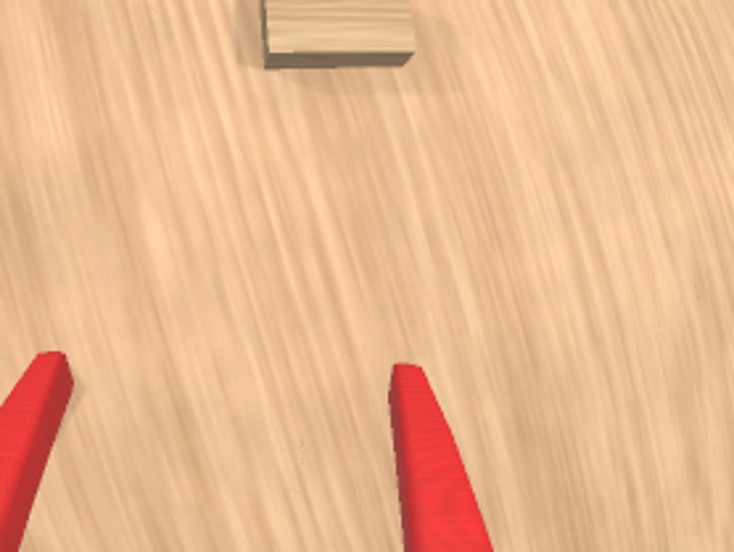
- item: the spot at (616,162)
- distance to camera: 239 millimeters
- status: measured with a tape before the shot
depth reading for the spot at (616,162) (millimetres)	239
